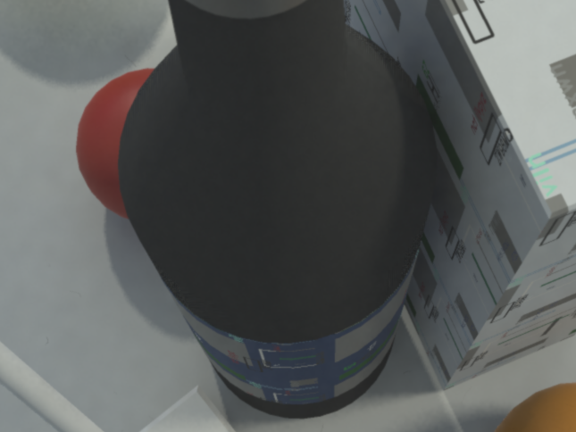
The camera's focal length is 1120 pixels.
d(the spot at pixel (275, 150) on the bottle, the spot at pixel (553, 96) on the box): 6 cm
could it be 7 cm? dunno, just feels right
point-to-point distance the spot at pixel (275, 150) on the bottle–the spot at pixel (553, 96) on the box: 6 cm
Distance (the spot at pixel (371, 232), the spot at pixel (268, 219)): 3 cm
